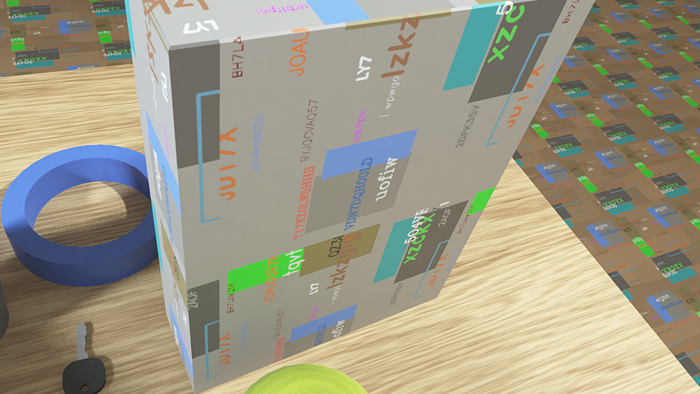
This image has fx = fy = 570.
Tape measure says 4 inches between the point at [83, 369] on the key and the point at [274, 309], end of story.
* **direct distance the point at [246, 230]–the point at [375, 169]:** 2 inches
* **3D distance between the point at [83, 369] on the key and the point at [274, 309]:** 4 inches
